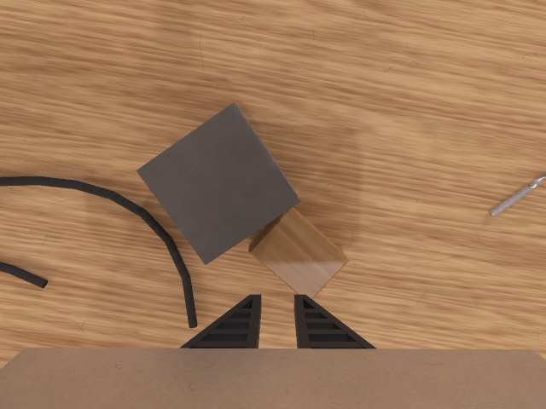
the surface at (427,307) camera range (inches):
9.2
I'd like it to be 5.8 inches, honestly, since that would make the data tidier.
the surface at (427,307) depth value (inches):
9.2
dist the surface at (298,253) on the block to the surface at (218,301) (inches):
2.2
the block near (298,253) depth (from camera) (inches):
8.3
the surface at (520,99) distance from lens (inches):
8.6
